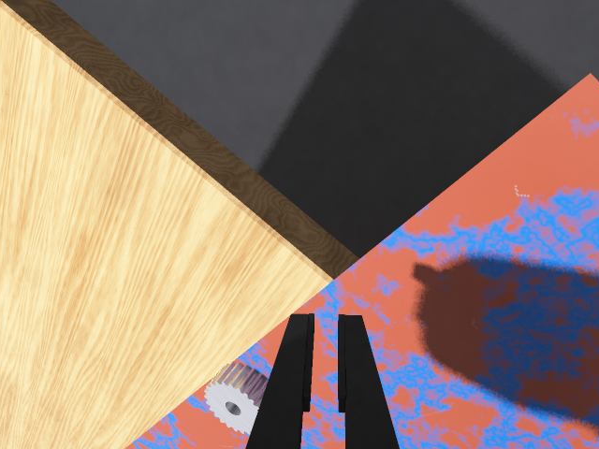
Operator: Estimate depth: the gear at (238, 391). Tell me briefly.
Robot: Measured from the camera, the gear at (238, 391) is 248 millimeters away.
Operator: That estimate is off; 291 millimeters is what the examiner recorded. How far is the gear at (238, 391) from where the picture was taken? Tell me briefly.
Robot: The camera is separated from the gear at (238, 391) by 291 millimeters.
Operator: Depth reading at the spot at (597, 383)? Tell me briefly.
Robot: In camera coordinates, the spot at (597, 383) has a depth of 193 millimeters.
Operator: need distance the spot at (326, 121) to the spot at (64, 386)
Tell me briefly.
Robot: A string stretched from the spot at (326, 121) to the spot at (64, 386) would measure 817 millimeters.
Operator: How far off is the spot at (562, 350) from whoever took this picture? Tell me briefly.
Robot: Seen from the camera, the spot at (562, 350) lies at a depth of 194 millimeters.
